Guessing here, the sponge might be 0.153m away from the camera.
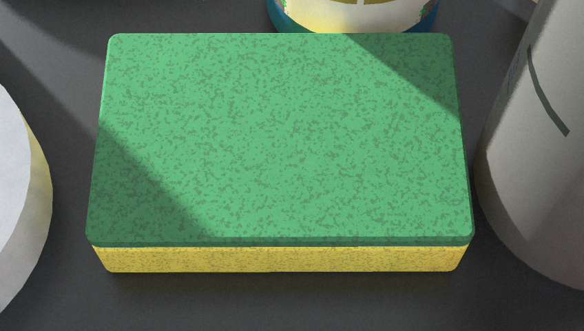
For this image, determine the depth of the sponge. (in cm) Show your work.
Actual span ≈ 10.6 cm
Edge pixels: (95, 152), (465, 152)
Span in the image = 465 − 95 = 370 px
Focal length ≈ 800 px
Distance = focal length × actual span ÷ span in the image = 800 × 10.6 ÷ 370 = 22.9 cm
